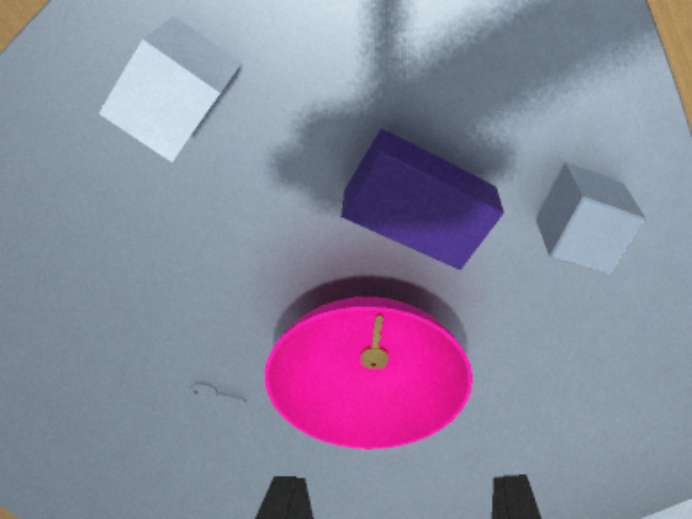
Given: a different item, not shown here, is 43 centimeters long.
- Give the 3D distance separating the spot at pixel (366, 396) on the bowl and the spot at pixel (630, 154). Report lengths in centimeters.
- The spot at pixel (366, 396) on the bowl and the spot at pixel (630, 154) are 27.2 centimeters apart.
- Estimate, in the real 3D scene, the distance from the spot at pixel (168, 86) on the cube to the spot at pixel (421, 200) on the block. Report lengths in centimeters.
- The segment joining the spot at pixel (168, 86) on the cube and the spot at pixel (421, 200) on the block has a length of 15.4 centimeters.
